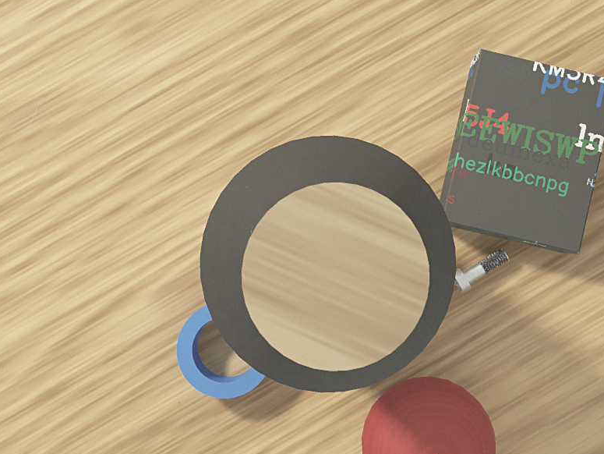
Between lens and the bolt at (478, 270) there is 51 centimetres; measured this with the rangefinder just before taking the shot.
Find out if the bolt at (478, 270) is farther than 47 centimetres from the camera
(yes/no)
yes

